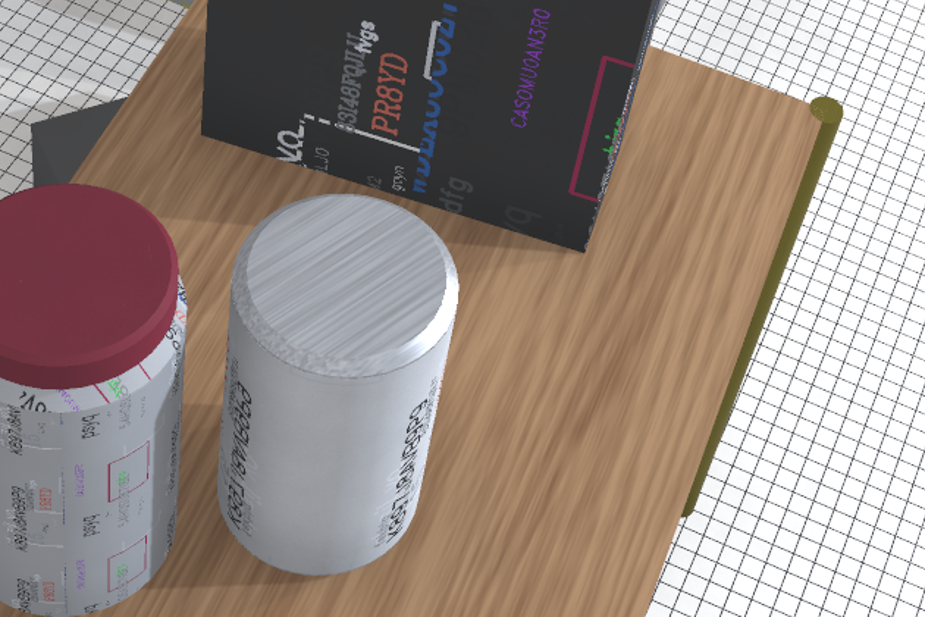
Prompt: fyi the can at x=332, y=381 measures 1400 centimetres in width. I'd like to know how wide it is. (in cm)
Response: Roughly 6.3 centimetres. The 1400 centimetres figure must have the wrong number or unit.

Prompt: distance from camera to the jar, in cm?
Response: 58.7 centimetres

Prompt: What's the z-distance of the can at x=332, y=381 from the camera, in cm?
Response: 61.6 centimetres

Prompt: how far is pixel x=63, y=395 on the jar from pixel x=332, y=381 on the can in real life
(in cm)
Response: 7.4 centimetres

